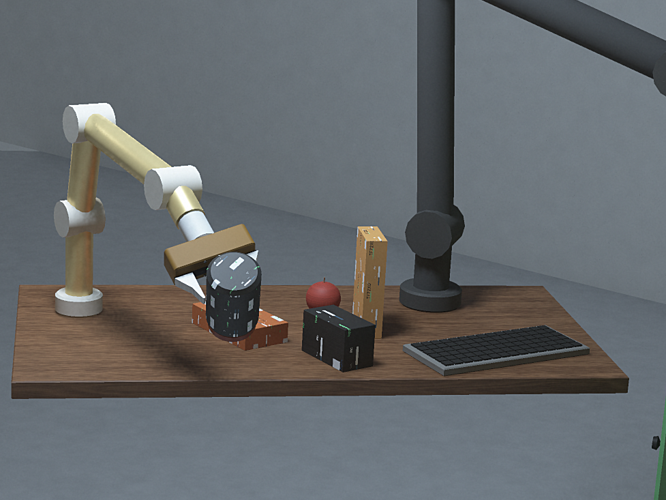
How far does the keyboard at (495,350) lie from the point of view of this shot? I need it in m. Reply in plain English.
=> That's 2.76 metres.
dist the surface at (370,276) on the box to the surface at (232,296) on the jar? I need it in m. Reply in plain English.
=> Roughly 0.49 metres in a straight line.
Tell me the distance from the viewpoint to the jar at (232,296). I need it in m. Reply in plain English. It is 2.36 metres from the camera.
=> 2.36 metres from the camera.
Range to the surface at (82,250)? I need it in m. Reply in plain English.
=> The camera is 2.85 metres from the surface at (82,250).
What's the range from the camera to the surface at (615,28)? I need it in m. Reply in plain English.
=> The depth is 2.8 metres.
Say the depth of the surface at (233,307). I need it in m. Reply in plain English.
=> The camera is 2.38 metres from the surface at (233,307).
